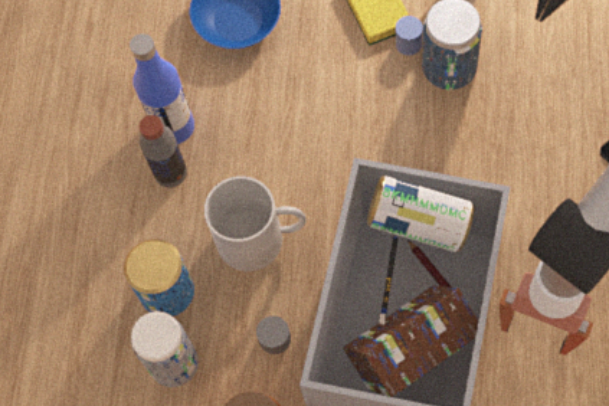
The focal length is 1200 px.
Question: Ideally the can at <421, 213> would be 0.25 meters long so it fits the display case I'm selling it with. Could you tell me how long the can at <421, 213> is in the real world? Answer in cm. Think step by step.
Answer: Distance from the camera: about 146.1 cm
Endpoints: (372, 199), (468, 228)
Apparent size = sqrt((468 - 372)^2 + (228 - 199)^2) = 100 px
Real size = distance from the camera * apparent size / focal length = 146.1 * 100 / 1200 = 12.2 cm
